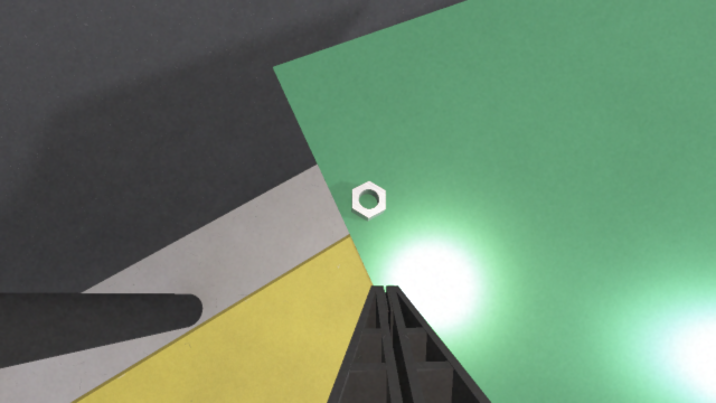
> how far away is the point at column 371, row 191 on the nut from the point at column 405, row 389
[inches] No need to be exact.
approximately 5 inches
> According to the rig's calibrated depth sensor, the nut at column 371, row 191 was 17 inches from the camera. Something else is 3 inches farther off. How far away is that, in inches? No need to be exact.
20 inches
